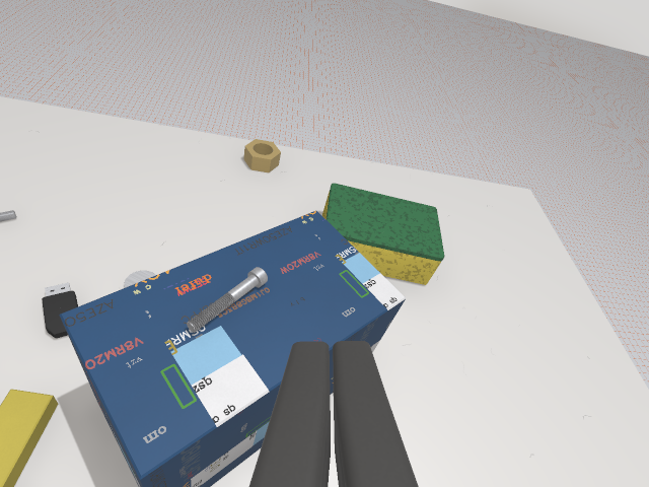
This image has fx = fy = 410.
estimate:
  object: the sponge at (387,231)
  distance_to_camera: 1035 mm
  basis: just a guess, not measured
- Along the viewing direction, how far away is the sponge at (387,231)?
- 337 mm
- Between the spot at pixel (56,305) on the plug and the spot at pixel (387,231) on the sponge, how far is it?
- 244 mm
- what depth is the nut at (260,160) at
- 408 mm
